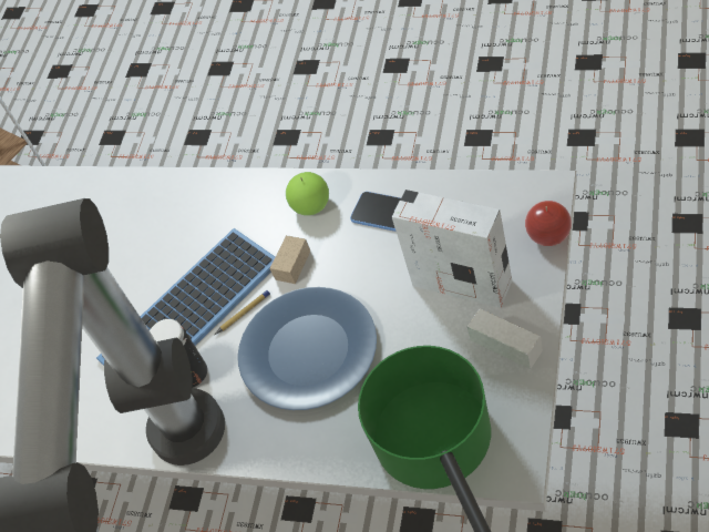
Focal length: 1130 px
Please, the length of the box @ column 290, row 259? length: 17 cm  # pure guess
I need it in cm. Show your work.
Distance from the camera ≈ 208.6 cm
Edge pixels: (280, 281), (299, 238)
Size in the image = √((299 − 280)² + (281 − 238)²) = 47 px
Real size = distance from the camera × size in the image / focal length = 208.6 × 47 / 1130 = 8.7 cm
